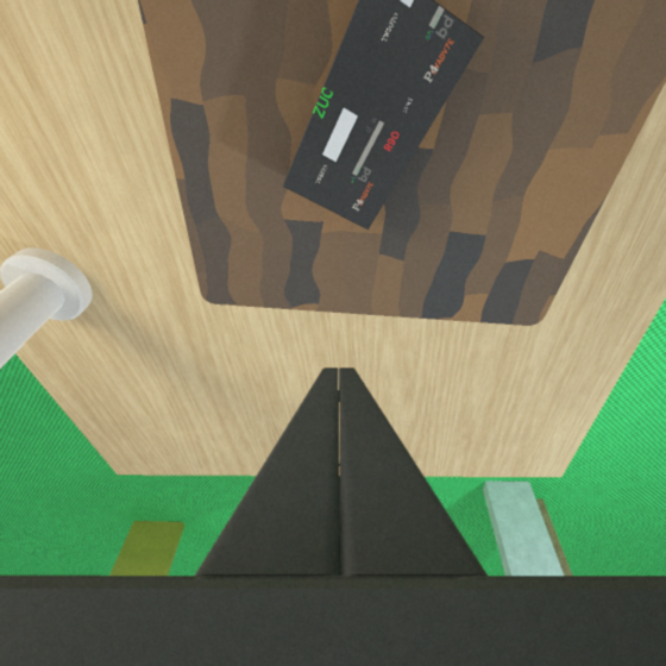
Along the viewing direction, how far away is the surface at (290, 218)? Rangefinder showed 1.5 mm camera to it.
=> 1.5 mm can't be right. It looks like about 384 mm.
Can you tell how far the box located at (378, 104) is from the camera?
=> approx. 290 mm
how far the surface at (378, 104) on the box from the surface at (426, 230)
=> approx. 133 mm
